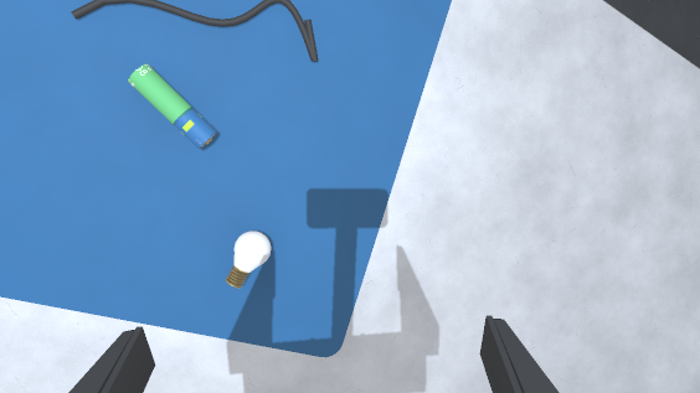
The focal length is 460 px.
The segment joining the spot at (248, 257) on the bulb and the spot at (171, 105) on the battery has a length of 120 mm.
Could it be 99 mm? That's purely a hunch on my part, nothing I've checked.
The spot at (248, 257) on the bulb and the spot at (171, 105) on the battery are 120 mm apart.
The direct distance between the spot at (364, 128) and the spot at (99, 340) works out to 261 mm.
